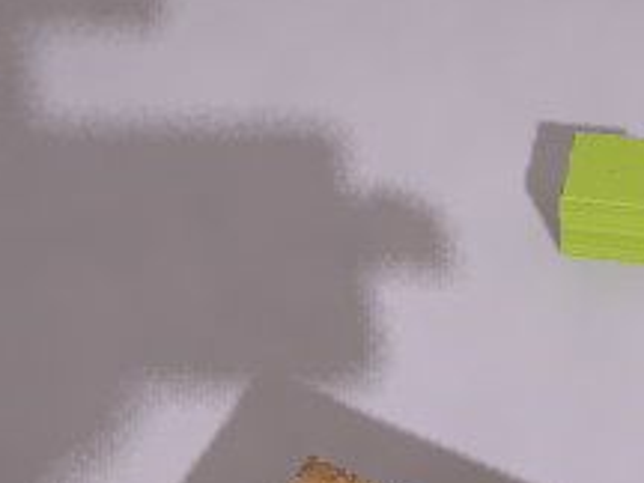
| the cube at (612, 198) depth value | 15.4 in |
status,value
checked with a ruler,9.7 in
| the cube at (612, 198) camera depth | 9.7 in |
